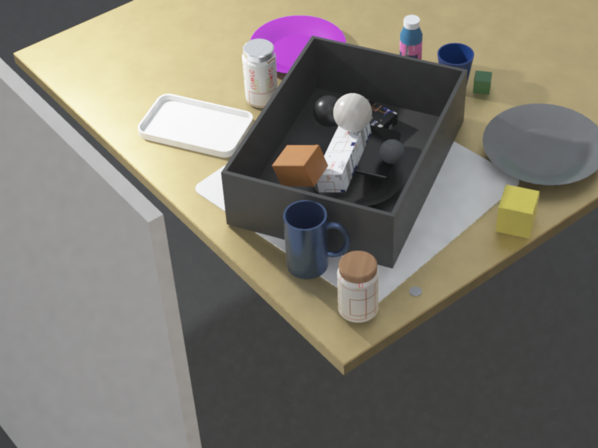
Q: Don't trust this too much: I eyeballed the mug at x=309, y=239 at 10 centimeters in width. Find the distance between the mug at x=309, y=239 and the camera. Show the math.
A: Actual size: about 10.4 cm
Endpoints: (285, 241), (349, 236)
Size in pixels = sqrt((349 - 285)^2 + (241 - 236)^2) = 64 px
Focal length: about 1230 px
Depth = focal length * actual size / size in pixels = 1230 * 10.4 / 64 = 199.9 cm
